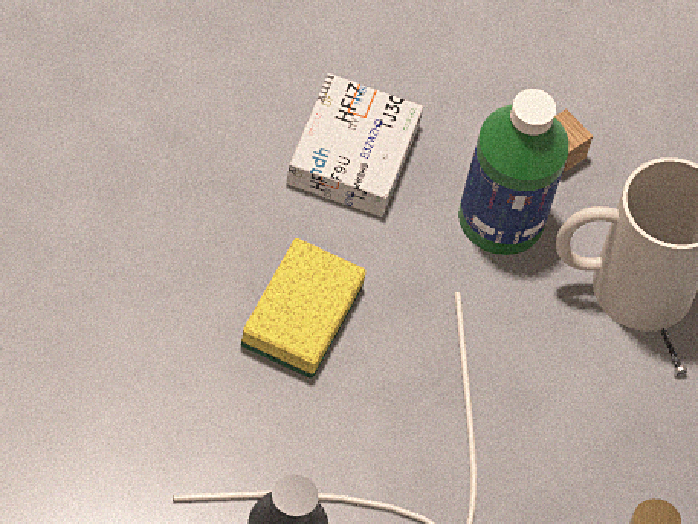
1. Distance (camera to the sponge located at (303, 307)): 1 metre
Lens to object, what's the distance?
1 metre
